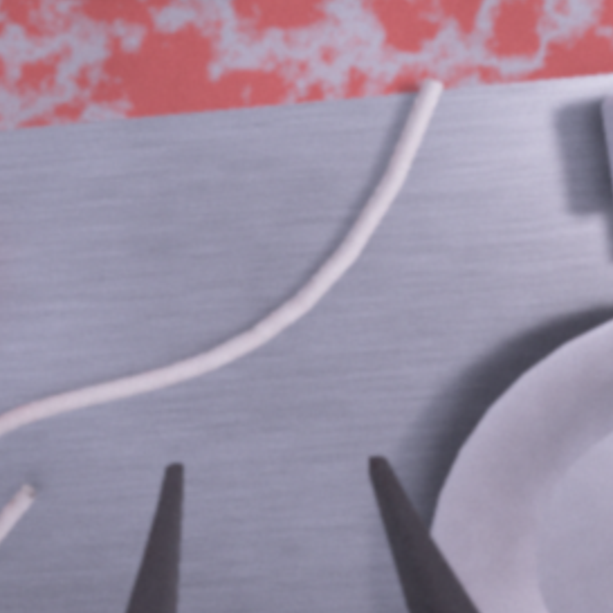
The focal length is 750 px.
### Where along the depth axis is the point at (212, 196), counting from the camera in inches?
9.3

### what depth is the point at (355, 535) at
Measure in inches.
10.4

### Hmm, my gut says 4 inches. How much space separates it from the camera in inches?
10.4

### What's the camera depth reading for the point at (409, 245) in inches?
9.6

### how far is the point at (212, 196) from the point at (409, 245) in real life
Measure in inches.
2.6

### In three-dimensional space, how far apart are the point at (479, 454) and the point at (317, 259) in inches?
3.1

